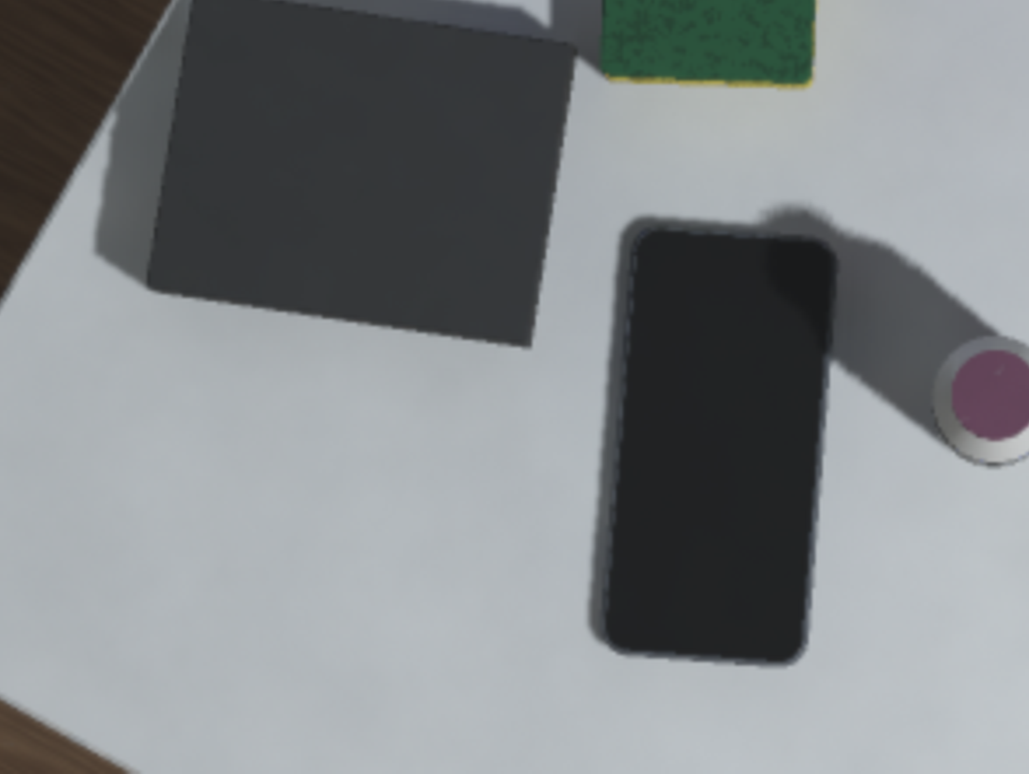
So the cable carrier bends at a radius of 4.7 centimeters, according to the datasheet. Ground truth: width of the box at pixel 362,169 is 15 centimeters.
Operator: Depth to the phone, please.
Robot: Measured from the camera, the phone is 270 centimeters away.
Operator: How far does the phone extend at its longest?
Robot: Along its longest axis, the phone measures 16 centimeters.
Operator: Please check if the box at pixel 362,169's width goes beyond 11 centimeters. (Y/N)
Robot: Y
